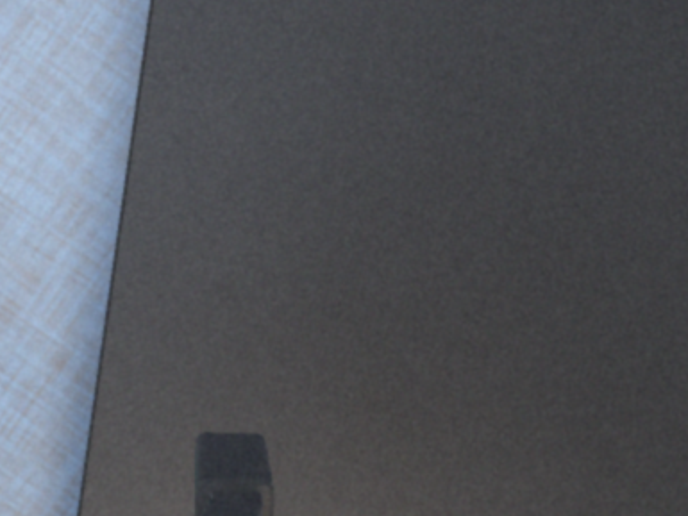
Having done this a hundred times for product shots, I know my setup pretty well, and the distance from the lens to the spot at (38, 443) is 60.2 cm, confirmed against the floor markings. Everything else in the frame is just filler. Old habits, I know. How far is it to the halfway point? 30.1 cm
